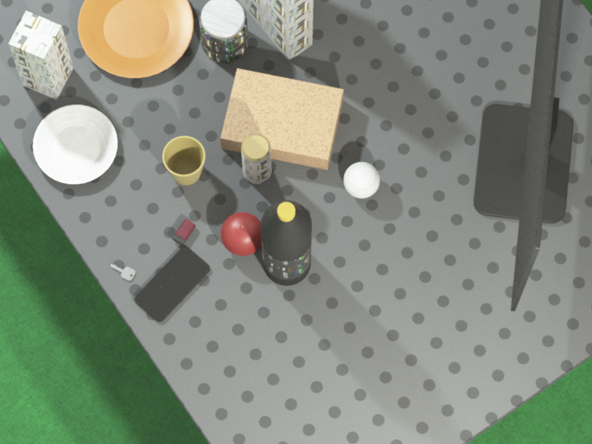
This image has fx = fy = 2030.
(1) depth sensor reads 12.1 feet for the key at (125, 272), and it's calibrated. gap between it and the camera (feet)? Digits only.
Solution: 12.1
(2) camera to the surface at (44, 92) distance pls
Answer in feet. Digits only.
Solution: 12.4
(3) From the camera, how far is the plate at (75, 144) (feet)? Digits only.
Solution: 12.3
